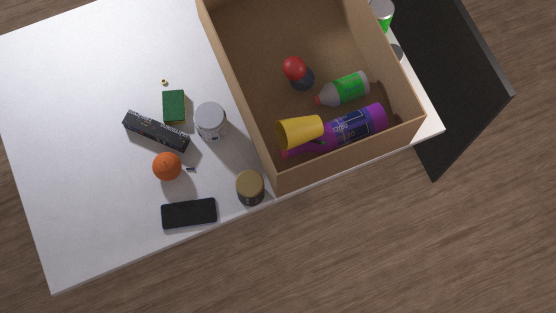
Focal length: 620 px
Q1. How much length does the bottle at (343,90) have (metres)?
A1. The overall length of the bottle at (343,90) works out to 0.16 m.

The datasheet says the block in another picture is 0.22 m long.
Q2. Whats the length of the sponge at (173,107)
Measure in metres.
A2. The span of the sponge at (173,107) along its longest direction is 0.1 m.

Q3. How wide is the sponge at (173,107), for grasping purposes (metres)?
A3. The sponge at (173,107) has a width of 0.06 m.

